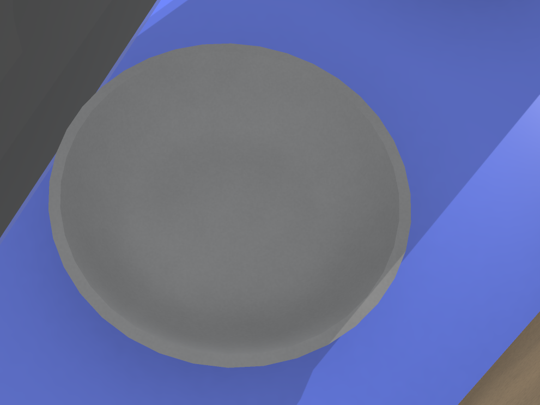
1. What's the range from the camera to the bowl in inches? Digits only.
9
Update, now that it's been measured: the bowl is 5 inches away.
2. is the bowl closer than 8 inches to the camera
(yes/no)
yes
